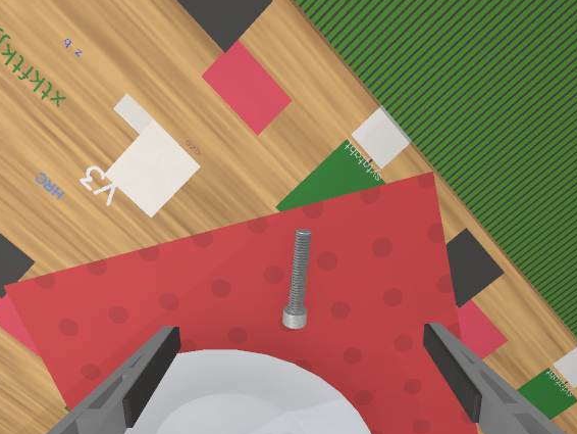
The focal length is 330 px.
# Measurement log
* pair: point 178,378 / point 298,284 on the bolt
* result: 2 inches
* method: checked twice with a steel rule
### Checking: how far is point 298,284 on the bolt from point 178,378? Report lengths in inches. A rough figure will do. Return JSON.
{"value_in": 2}

